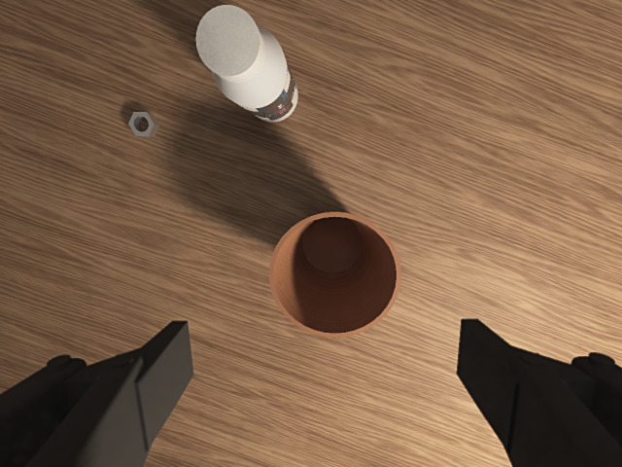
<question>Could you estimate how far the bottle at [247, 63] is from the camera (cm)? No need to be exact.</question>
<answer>The distance from the camera to the bottle at [247, 63] is 15 centimetres.</answer>
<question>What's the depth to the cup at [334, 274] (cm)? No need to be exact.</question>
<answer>In camera coordinates, the cup at [334, 274] has a depth of 30 centimetres.</answer>
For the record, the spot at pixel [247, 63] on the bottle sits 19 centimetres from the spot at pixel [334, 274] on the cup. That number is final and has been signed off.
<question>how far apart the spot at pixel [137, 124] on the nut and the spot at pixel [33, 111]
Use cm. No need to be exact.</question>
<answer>The straight-line distance between the spot at pixel [137, 124] on the nut and the spot at pixel [33, 111] is 9 centimetres.</answer>
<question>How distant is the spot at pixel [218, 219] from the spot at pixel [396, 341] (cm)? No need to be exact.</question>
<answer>From the spot at pixel [396, 341] to the spot at pixel [218, 219] it is 20 centimetres.</answer>
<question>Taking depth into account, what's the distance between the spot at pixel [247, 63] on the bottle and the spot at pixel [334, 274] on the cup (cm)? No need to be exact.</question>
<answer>Measured in 3D, the distance from the spot at pixel [247, 63] on the bottle to the spot at pixel [334, 274] on the cup is 19 centimetres.</answer>
